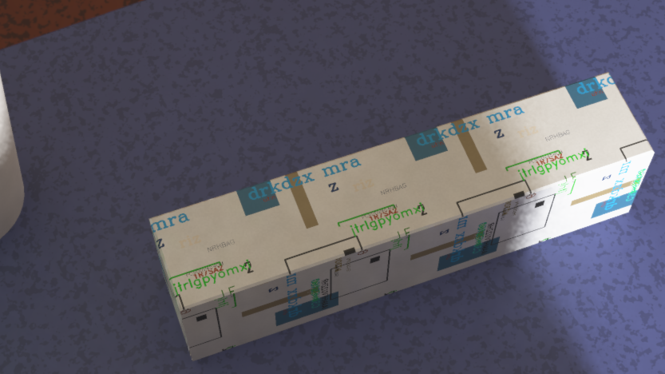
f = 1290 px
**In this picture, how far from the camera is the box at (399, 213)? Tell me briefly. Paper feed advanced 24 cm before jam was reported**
The box at (399, 213) sits 45.7 cm from the camera.

